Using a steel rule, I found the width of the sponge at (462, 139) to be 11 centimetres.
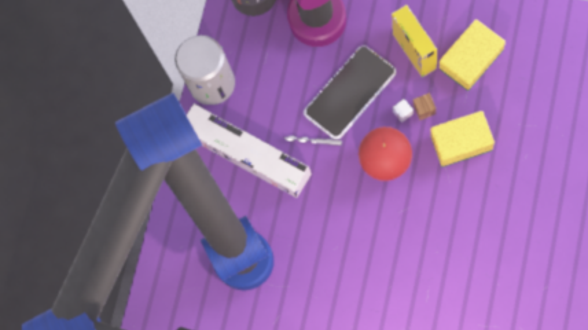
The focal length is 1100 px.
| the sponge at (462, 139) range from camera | 214 centimetres |
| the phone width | 9 centimetres |
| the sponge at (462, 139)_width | 11 centimetres |
